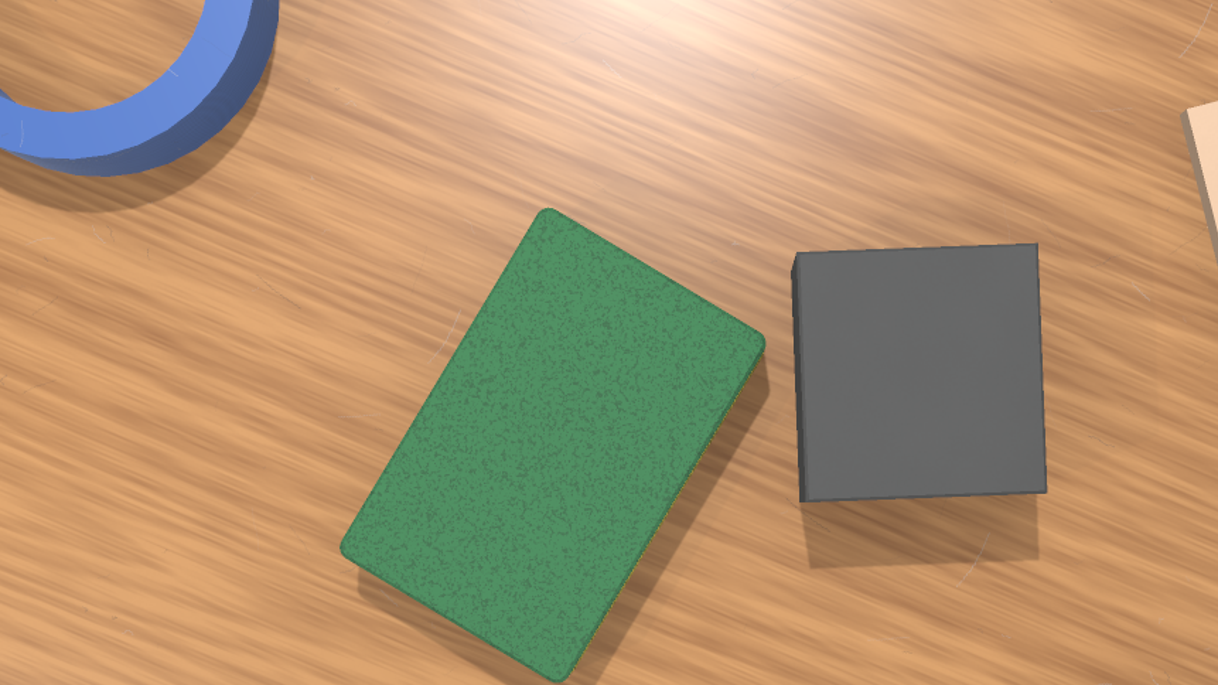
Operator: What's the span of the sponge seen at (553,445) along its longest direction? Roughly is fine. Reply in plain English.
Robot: close to 11 cm
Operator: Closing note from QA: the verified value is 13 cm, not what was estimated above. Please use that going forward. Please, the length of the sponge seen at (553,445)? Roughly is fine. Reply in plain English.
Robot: The stated value is 13 cm.
